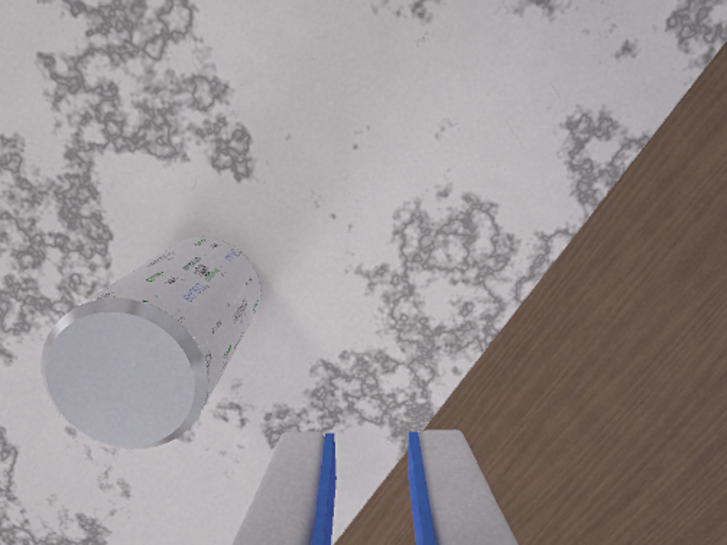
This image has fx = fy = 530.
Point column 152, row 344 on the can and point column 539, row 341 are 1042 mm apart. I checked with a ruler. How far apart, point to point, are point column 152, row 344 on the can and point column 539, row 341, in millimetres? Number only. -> 1042
